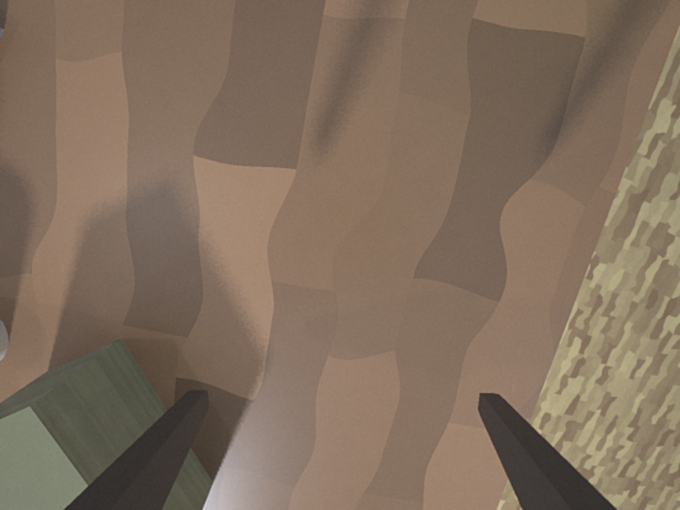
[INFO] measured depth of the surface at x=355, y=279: 6.5 inches
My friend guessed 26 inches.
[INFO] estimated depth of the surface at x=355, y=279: 6.5 inches
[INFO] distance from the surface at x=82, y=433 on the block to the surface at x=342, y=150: 5.9 inches
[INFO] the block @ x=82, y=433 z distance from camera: 5.3 inches
